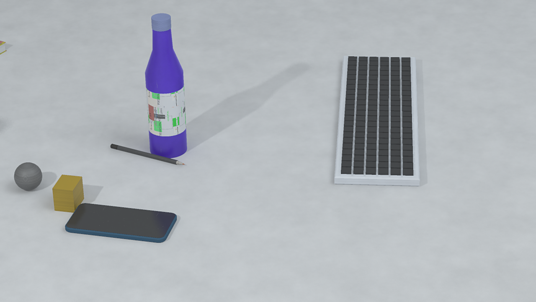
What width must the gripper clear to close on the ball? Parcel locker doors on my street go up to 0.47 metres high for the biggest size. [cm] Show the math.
Depth ≈ 213.5 cm
Edge pixels: (18, 186), (37, 166)
Span in pixels = √((37 − 18)² + (186 − 166)²) = 28 px
Focal length ≈ 1400 px
Actual span = depth × span in pixels / focal length = 213.5 × 28 / 1400 = 4.3 cm
